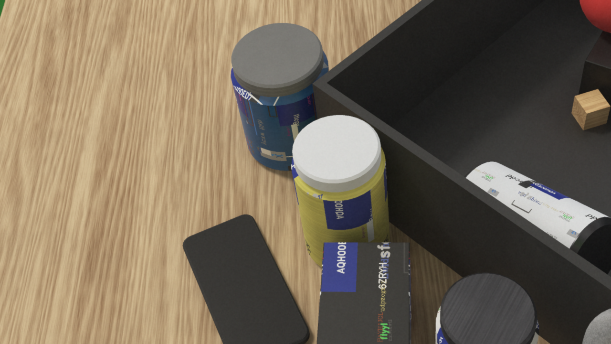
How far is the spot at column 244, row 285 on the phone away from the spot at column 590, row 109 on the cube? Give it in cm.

Approx. 35 cm

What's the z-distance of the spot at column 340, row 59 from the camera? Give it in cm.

Approx. 91.9 cm

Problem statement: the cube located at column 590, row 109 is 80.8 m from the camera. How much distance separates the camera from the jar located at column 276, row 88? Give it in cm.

Approx. 74.7 cm

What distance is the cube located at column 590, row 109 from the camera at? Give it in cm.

Roughly 80.8 cm. The 80.8 m figure must have the wrong number or unit.

